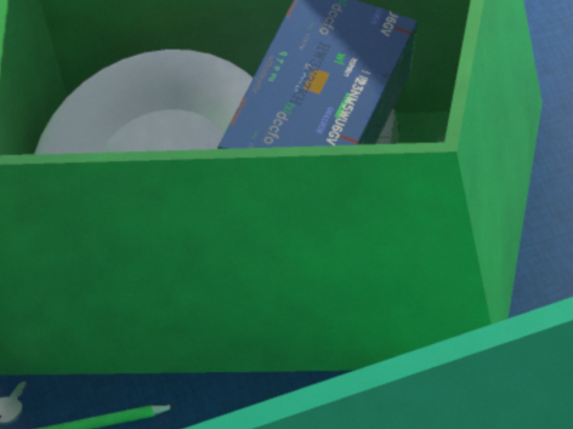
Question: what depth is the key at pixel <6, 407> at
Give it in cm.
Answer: ~291 cm

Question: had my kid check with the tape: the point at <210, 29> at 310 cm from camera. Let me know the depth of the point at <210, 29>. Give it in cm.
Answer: 310 cm

